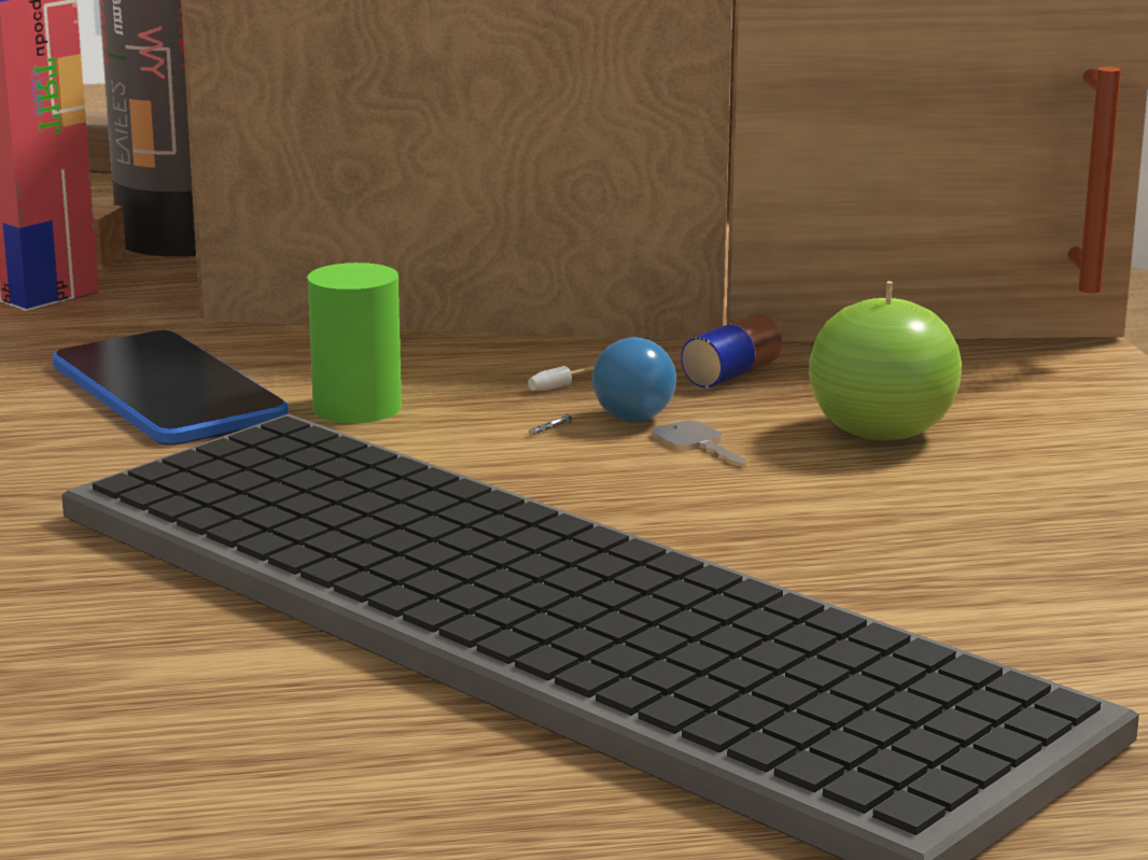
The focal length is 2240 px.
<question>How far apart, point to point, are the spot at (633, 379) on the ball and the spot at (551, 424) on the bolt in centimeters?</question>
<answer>4.5</answer>
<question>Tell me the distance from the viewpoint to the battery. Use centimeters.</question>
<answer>110.1</answer>
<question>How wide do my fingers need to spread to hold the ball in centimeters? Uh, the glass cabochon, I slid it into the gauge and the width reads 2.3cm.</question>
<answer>3.9</answer>
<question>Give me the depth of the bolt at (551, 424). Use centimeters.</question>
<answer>105.6</answer>
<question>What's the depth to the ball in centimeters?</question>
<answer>104.2</answer>
